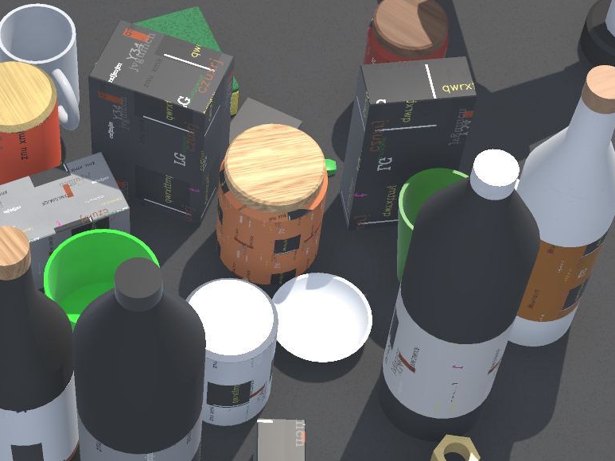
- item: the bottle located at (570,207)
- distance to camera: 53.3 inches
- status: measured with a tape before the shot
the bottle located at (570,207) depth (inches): 53.3
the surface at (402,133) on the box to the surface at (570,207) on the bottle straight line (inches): 7.2
